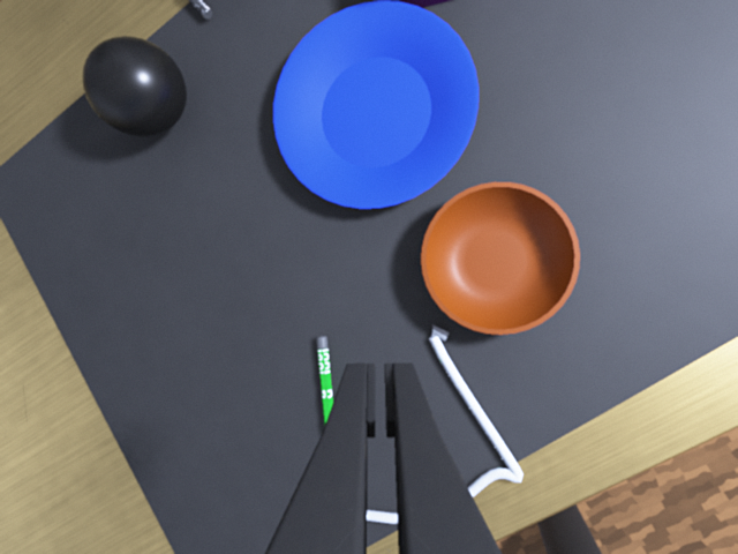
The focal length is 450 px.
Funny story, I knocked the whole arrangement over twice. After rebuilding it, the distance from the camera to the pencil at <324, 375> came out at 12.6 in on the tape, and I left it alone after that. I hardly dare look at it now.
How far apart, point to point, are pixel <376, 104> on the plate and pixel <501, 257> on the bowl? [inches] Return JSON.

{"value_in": 5.5}

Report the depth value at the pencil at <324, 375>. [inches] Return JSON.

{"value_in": 12.6}

